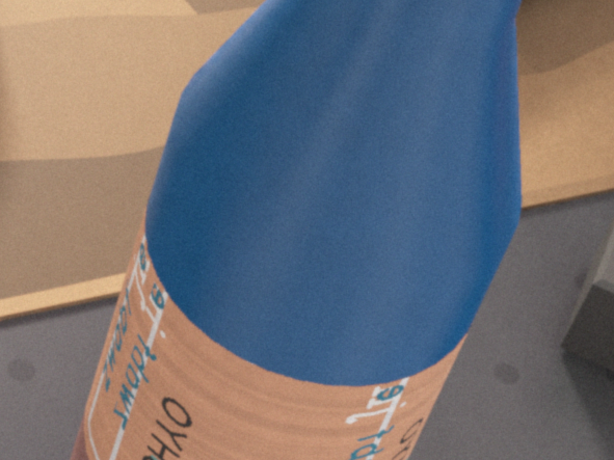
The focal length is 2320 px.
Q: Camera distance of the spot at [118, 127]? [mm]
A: 571
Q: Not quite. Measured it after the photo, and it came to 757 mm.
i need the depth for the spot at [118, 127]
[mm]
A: 757
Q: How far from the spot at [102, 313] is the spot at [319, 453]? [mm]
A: 194
